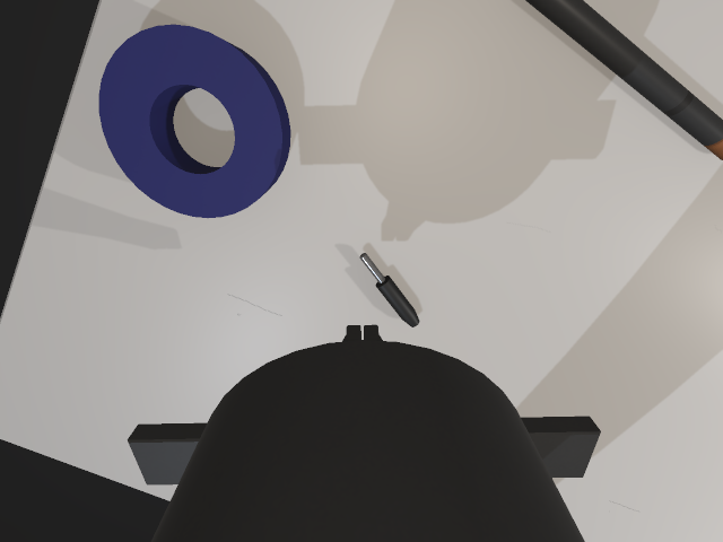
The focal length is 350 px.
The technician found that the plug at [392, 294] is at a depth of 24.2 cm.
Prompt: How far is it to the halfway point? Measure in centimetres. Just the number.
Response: 12.1

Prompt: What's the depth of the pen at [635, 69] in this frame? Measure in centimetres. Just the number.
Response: 18.6

